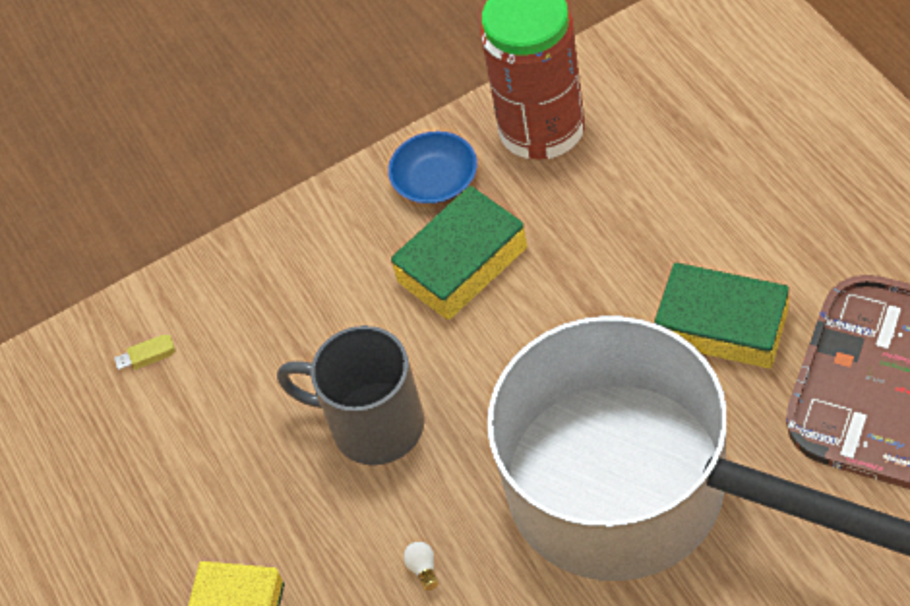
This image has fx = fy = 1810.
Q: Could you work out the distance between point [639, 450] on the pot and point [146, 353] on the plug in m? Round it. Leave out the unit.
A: 0.4
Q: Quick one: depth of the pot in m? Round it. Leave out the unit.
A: 1.4
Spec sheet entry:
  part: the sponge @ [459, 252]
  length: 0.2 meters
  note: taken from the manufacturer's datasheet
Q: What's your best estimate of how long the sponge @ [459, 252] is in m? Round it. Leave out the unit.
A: 0.2
